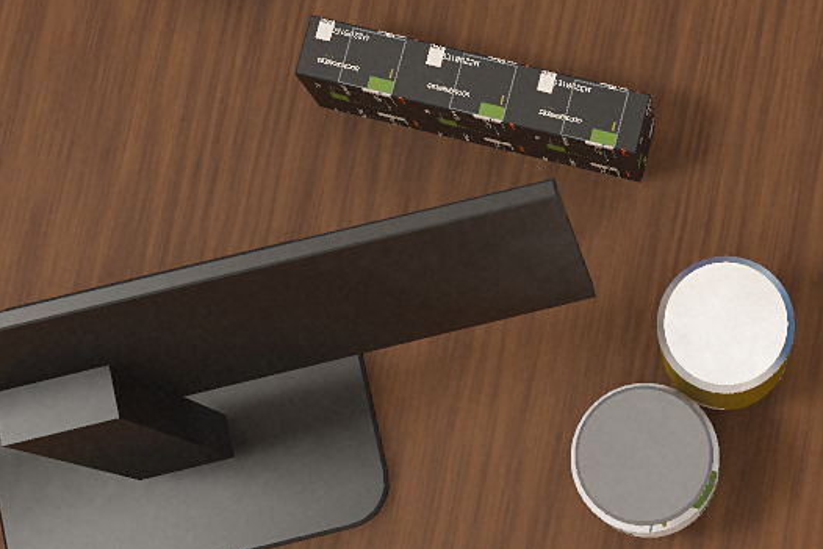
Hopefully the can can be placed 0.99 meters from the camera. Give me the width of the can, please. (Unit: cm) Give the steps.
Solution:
Depth ≈ 128.1 cm
Edge pixels: (657, 333), (794, 333)
Size in the image = 794 - 657 = 137 px
Focal length ≈ 2400 px
Physical size = depth * size in the image / focal length = 128.1 * 137 / 2400 = 7.3 cm
